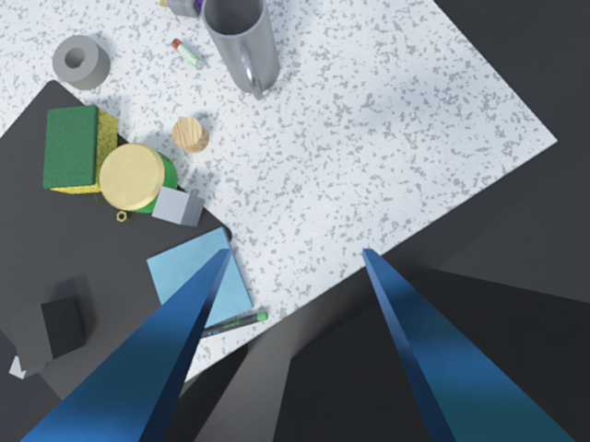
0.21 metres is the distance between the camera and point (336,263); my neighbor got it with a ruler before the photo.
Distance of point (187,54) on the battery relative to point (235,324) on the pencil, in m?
0.27
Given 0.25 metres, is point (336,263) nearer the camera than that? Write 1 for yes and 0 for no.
1
